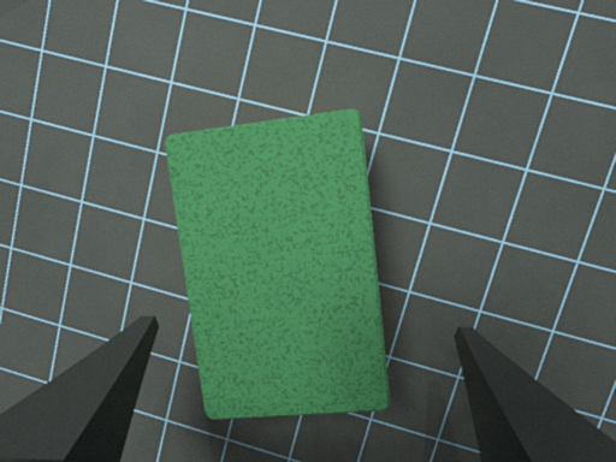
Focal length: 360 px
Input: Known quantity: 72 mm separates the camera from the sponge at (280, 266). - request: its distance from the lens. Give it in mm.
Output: That's 72 mm.
